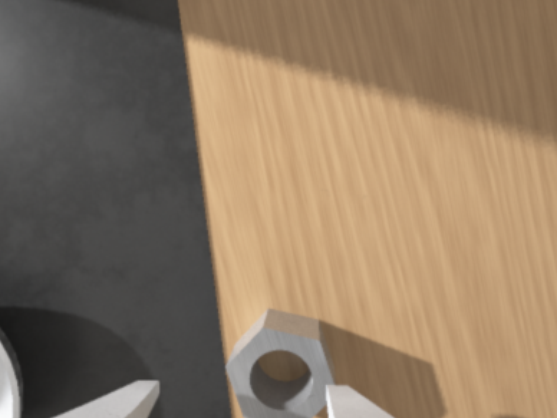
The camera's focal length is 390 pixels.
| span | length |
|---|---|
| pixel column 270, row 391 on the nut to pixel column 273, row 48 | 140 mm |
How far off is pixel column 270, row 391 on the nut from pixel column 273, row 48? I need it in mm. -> 140
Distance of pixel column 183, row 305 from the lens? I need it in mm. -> 169
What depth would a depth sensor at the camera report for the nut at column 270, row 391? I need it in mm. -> 160
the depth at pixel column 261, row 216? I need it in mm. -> 162
